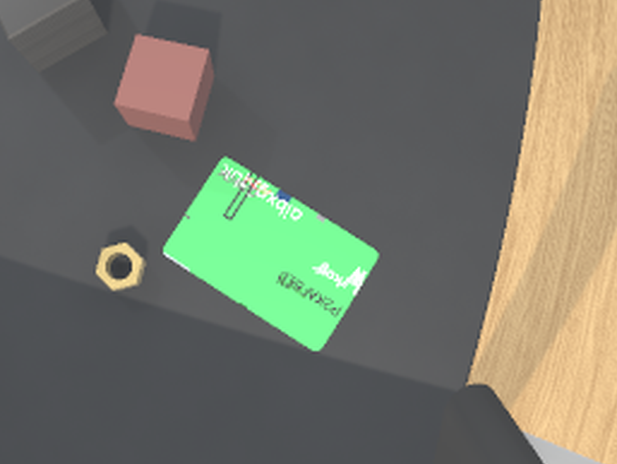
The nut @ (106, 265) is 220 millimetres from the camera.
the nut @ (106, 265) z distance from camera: 220 millimetres
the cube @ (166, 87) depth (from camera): 209 millimetres
